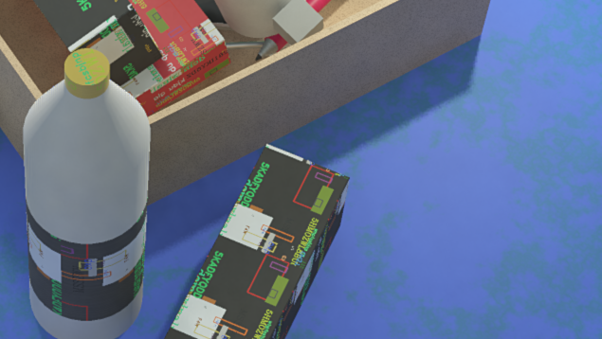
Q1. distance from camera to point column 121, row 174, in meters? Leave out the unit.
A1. 1.44

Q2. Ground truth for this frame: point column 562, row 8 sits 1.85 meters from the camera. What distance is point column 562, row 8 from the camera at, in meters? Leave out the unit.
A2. 1.85

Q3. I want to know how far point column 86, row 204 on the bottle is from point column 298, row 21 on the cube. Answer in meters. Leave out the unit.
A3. 0.33

